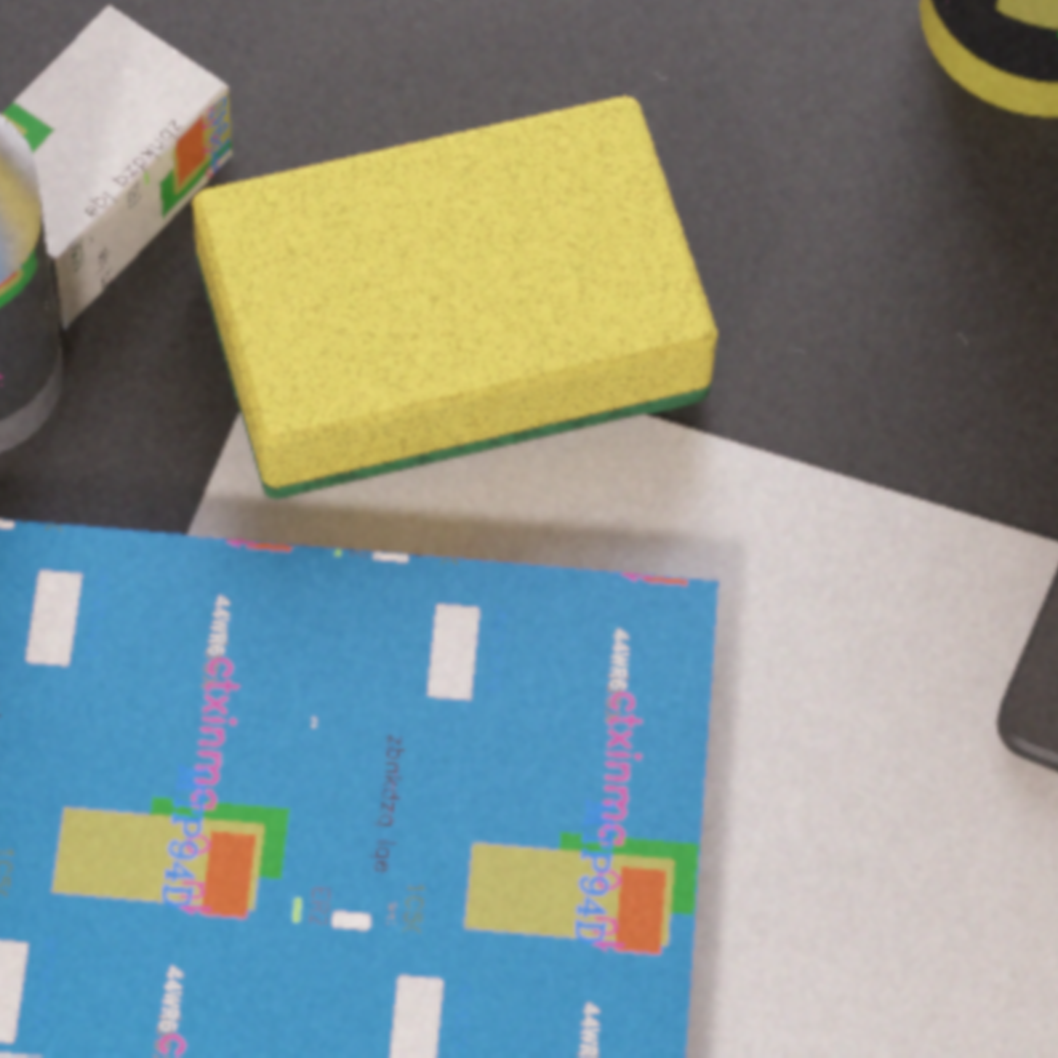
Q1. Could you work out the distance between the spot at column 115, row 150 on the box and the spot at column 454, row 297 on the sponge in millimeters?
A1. 93 millimeters

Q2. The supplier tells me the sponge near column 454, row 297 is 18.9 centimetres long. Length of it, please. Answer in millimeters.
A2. 189 millimeters

